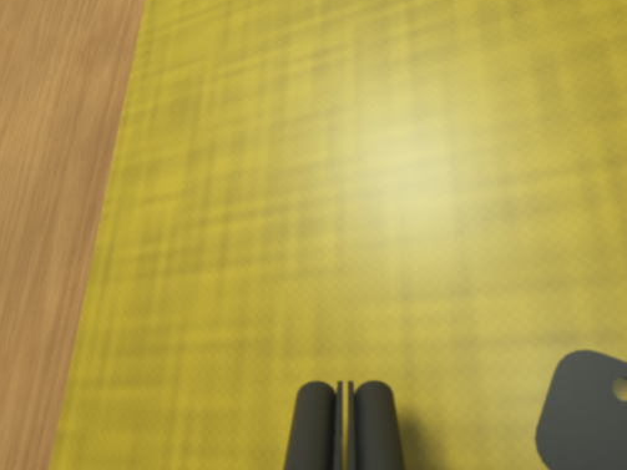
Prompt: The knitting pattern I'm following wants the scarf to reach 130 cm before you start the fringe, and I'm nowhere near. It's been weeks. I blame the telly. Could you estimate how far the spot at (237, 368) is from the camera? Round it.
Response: 11 cm.

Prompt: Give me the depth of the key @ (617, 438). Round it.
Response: 7 cm.

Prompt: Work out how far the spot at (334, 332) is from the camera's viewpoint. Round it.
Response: 11 cm.

